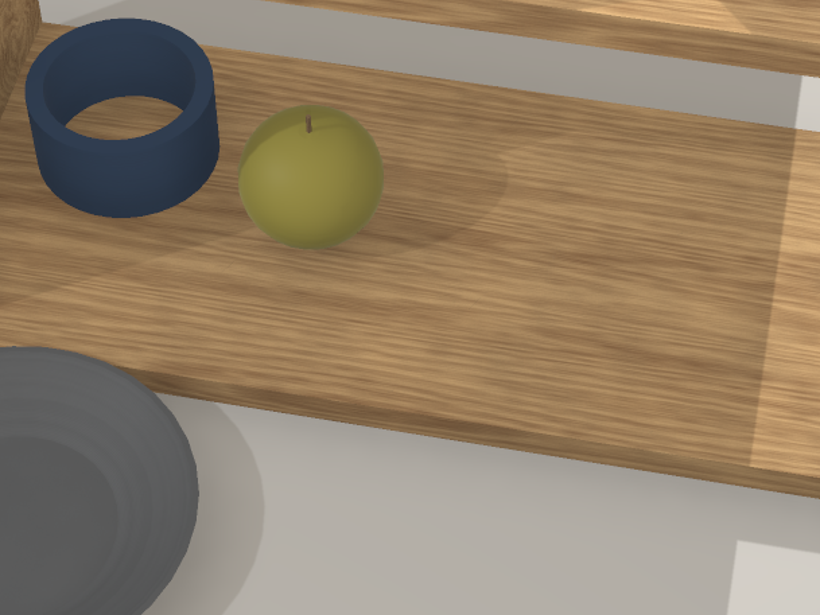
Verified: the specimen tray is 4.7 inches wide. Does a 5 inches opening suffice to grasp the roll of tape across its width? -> yep
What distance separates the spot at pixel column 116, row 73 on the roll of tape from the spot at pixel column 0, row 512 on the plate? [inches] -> 10
